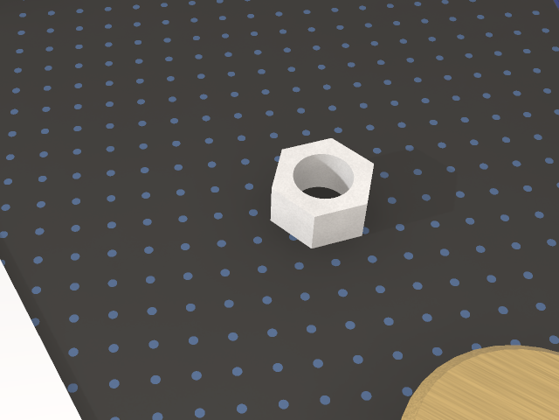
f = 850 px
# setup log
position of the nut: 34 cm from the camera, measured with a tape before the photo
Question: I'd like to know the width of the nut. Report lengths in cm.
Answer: 3.6 cm

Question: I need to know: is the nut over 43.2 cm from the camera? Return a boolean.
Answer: False

